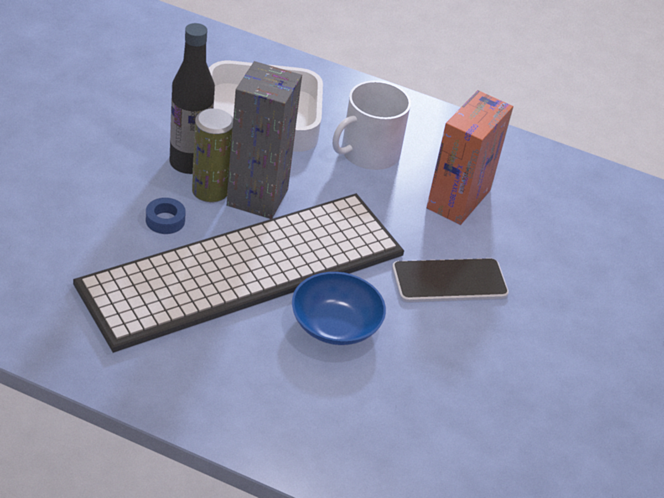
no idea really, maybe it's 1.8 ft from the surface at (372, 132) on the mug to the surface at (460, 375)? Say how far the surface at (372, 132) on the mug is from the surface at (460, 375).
1.4 ft.
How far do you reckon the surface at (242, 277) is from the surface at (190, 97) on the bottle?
0.9 ft.
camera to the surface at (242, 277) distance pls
5.4 ft.
